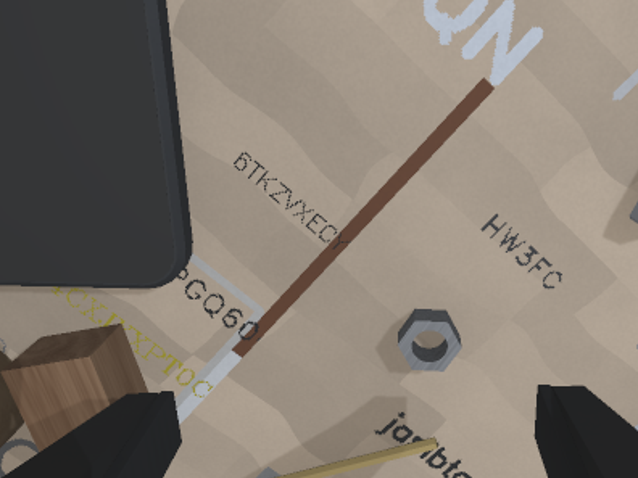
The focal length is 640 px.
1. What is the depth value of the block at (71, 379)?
14.7 centimetres
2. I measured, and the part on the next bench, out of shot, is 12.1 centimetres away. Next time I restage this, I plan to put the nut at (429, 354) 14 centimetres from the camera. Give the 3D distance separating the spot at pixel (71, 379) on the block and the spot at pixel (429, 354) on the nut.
8.1 centimetres
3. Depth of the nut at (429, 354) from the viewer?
14.8 centimetres
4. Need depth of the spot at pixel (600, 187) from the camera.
13.3 centimetres
